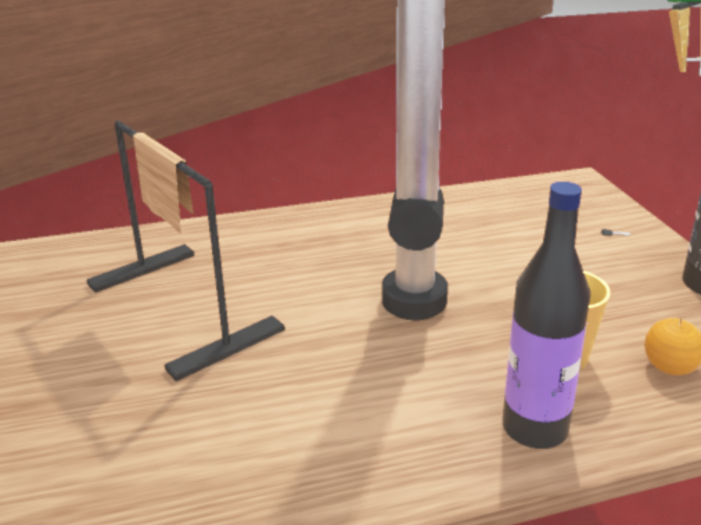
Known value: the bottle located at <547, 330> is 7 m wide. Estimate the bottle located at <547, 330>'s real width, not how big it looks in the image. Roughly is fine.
I think there's been a mix-up: it looks like 7 centimetres, not 7 m.
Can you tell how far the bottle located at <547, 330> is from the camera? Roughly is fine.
74 centimetres
